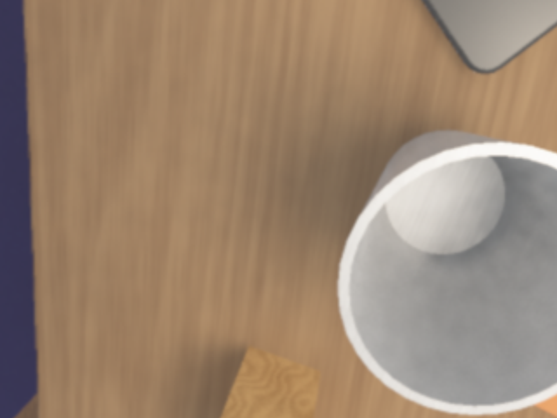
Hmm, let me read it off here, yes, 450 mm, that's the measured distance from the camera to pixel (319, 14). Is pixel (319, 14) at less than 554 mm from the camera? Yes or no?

Yes.

